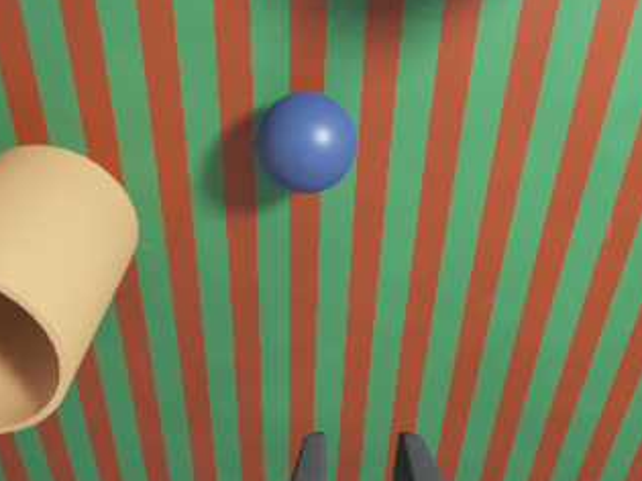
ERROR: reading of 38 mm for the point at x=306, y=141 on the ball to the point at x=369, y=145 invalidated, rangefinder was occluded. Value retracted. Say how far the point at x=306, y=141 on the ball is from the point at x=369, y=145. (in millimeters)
50
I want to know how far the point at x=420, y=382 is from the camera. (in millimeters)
321
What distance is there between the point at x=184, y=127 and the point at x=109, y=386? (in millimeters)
162
